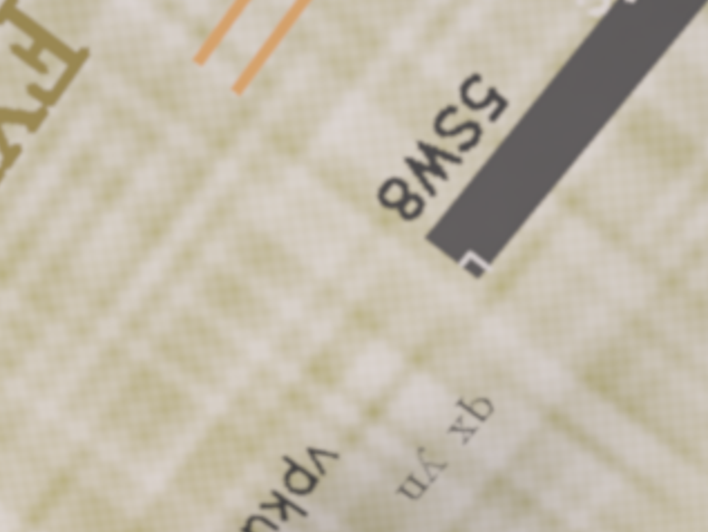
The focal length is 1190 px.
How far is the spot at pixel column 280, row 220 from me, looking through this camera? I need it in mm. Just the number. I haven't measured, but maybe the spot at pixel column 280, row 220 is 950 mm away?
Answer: 189
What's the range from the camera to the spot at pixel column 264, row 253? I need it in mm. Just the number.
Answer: 191
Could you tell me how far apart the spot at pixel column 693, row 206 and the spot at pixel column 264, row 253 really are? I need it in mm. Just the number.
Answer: 67
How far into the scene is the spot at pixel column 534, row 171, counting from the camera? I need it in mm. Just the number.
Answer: 182
